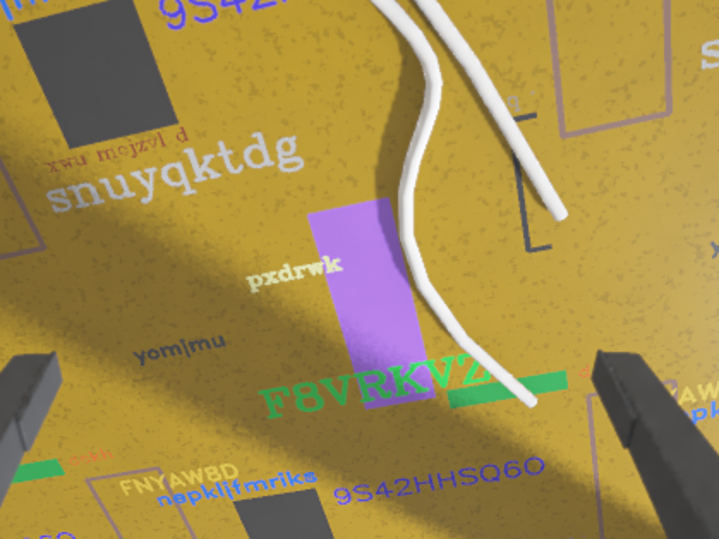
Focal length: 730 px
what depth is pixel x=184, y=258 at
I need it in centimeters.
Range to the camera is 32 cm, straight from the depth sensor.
32 cm

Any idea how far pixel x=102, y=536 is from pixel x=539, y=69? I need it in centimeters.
34.6 cm

